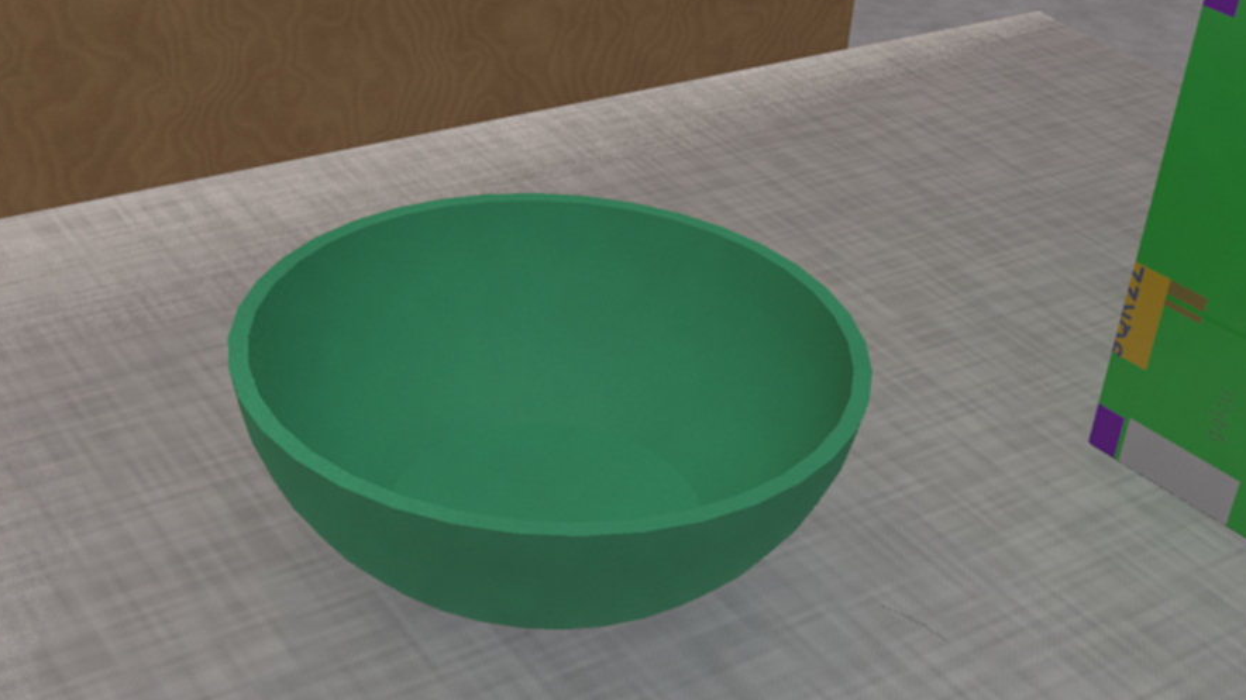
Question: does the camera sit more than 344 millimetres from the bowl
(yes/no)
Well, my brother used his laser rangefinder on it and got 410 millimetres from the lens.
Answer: Yes.

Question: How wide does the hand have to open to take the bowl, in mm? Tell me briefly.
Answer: 118 millimetres wide.

